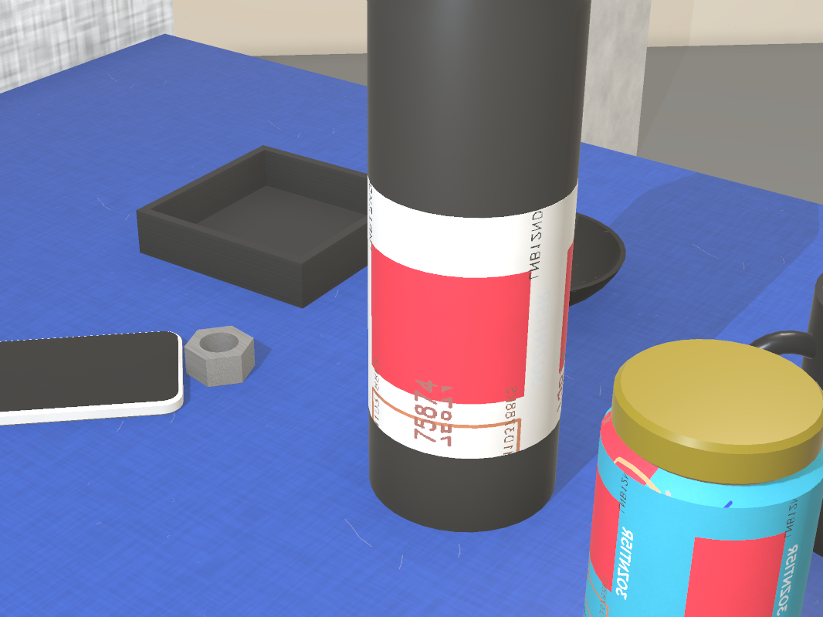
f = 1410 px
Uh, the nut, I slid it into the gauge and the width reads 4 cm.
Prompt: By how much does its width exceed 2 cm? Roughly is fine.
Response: 2 cm.

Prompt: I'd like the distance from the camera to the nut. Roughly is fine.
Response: 82 cm.

